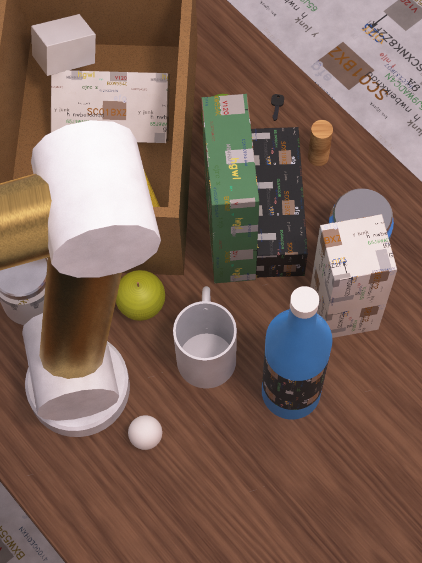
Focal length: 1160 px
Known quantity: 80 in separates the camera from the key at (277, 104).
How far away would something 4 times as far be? 320 in
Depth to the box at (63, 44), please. 75.2 in
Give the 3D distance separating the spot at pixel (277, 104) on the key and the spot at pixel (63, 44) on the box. 15.2 in
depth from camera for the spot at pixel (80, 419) 69.5 in
